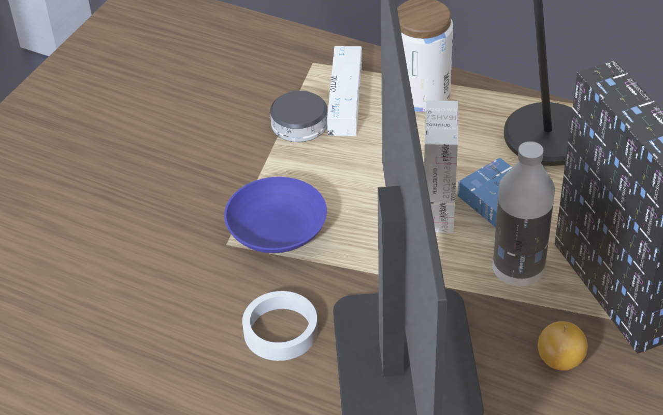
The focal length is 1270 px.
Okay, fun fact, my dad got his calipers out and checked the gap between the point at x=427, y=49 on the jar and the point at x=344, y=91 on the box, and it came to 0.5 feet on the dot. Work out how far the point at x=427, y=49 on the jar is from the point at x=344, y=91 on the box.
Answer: 0.5 feet
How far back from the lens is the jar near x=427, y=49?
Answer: 6 feet
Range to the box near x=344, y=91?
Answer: 6.3 feet
